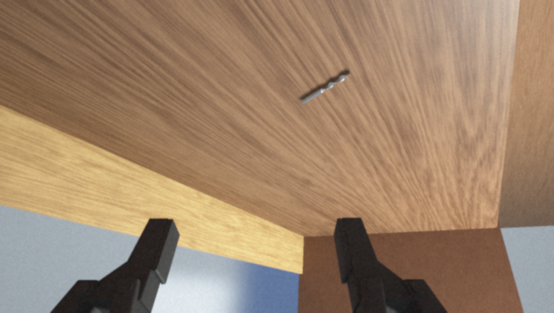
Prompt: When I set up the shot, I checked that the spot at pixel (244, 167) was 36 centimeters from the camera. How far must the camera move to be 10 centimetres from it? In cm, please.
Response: 26

